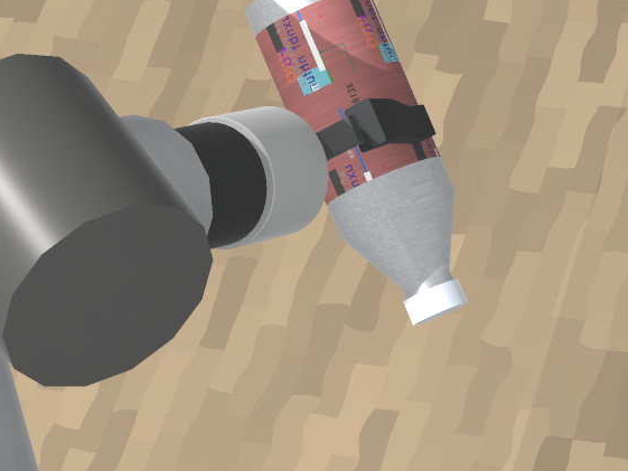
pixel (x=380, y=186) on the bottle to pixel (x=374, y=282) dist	5.1 ft.
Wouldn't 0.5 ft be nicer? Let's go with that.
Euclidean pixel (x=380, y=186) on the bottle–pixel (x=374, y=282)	5.1 ft.
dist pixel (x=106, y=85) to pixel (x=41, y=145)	6.7 ft.
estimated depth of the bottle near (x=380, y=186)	5.8 ft.
